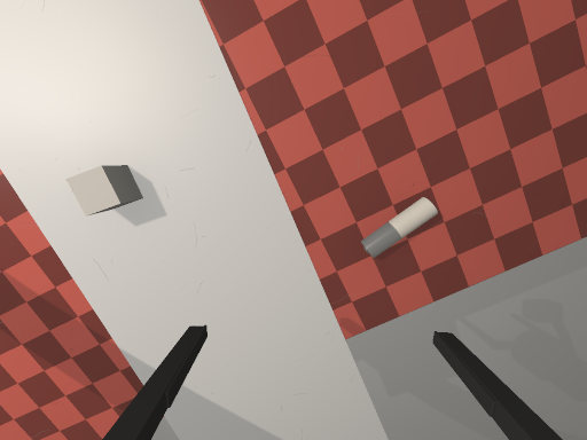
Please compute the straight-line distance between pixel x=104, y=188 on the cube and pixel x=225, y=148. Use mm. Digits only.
95
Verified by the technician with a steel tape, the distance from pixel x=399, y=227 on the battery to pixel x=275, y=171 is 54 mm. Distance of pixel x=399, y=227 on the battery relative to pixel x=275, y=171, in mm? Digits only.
54
